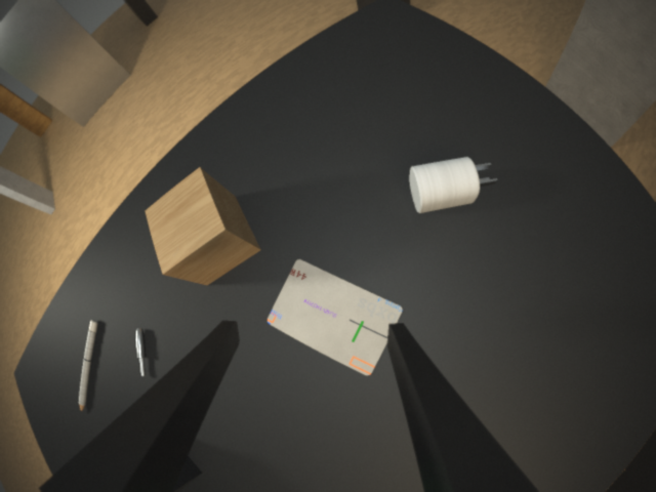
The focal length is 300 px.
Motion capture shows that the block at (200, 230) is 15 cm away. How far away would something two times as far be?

30 cm

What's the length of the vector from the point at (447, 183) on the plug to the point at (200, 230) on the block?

13 cm

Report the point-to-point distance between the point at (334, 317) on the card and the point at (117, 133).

157 cm

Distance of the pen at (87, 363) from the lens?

19 cm

